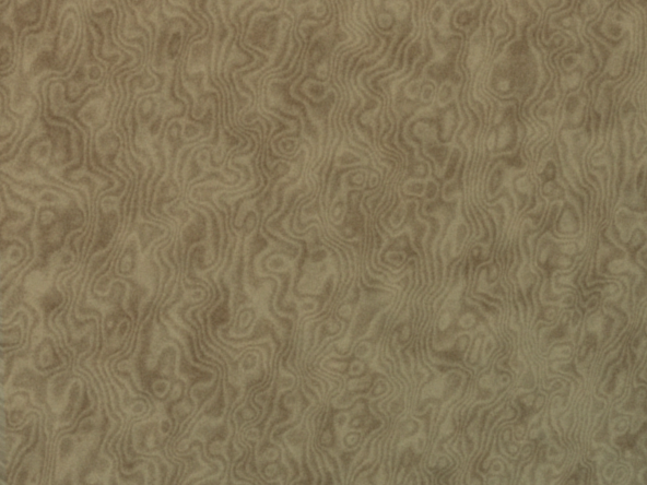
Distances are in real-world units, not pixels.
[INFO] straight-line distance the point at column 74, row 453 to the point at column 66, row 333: 0.12m
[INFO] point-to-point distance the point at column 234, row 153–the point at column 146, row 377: 0.23m
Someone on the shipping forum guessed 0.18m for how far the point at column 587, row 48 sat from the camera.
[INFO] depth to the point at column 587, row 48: 2.45m
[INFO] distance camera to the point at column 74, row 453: 2.21m
